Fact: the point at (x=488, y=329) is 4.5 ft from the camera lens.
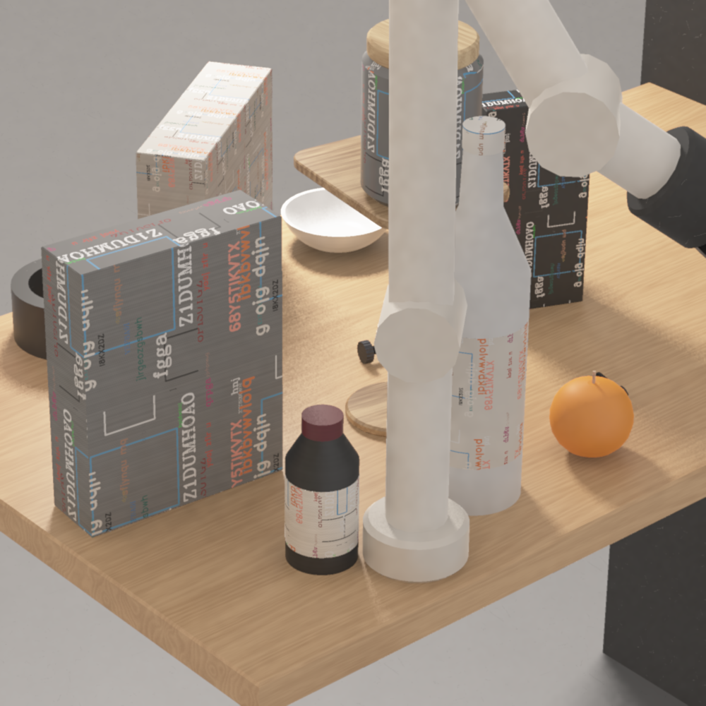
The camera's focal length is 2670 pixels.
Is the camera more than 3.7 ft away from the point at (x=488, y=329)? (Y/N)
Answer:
Y
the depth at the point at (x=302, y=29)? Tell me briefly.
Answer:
11.1 ft.
